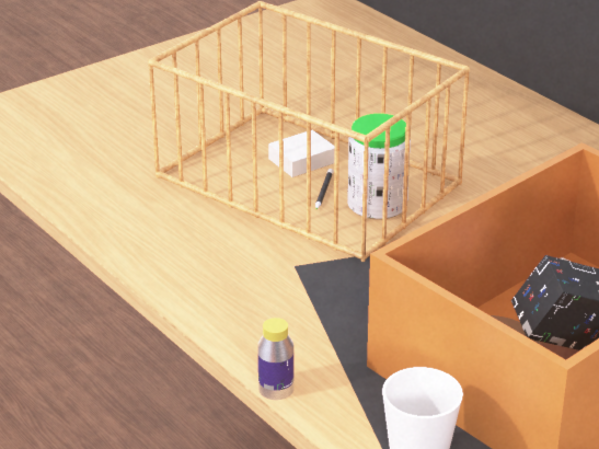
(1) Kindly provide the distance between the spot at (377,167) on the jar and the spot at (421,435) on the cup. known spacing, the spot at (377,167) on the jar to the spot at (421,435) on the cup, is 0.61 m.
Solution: I get 0.61 m.
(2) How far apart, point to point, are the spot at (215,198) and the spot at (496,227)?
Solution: It comes to 0.52 m.
